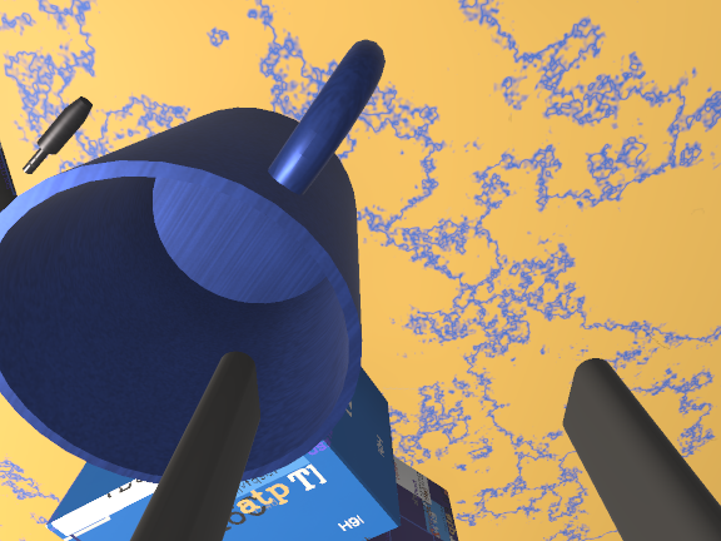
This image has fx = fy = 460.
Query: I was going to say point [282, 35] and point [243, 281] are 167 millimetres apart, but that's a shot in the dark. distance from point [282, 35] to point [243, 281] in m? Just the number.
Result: 0.099
